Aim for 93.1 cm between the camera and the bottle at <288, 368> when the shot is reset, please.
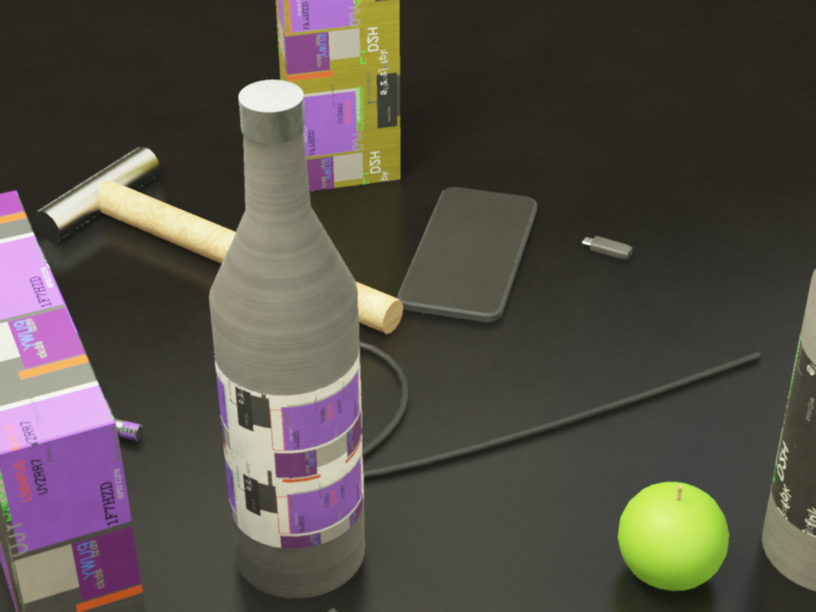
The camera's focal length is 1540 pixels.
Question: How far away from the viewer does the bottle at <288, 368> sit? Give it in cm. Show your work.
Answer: Physical size ~ 7.4 cm
Edge pixels: (214, 346), (359, 332)
Apparent size = sqrt((359 - 214)**2 + (346 - 332)**2) = 146 px
Depth = focal length * physical size / apparent size = 1540 * 7.4 / 146 = 78.1 cm
